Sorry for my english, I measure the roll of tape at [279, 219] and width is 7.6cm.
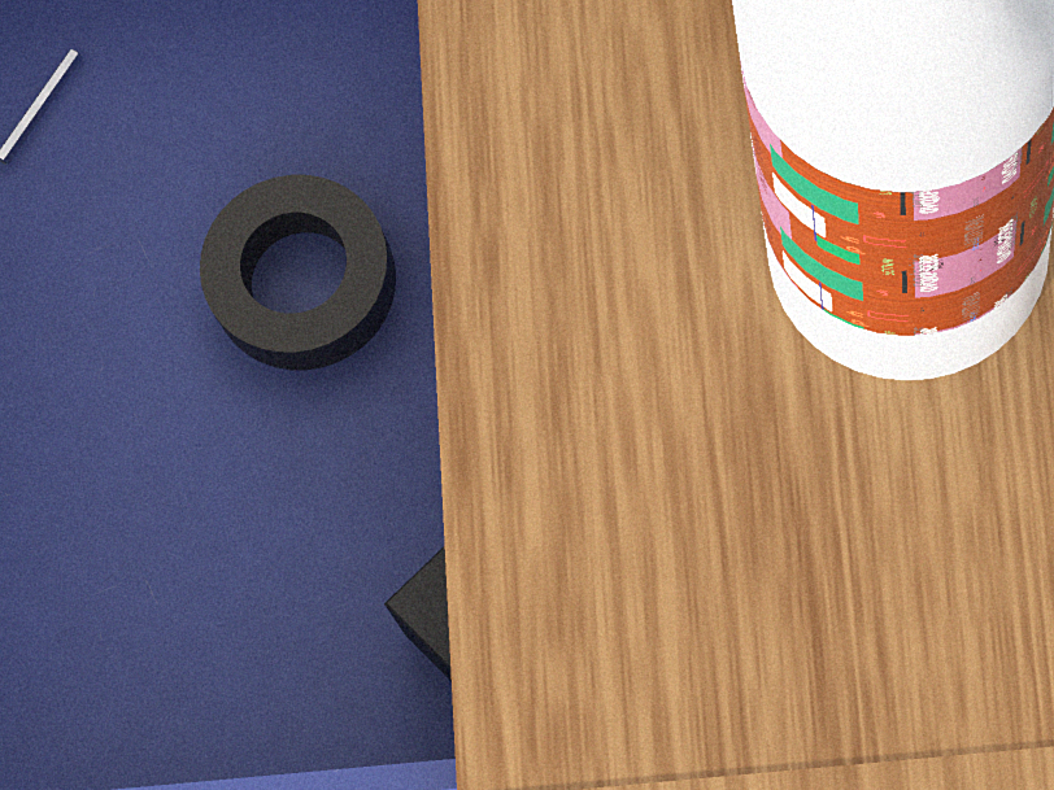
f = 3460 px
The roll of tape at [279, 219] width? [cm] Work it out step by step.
Actual span = 7.6 cm, as given
There's nothing to calculate: the width is 7.6 cm.
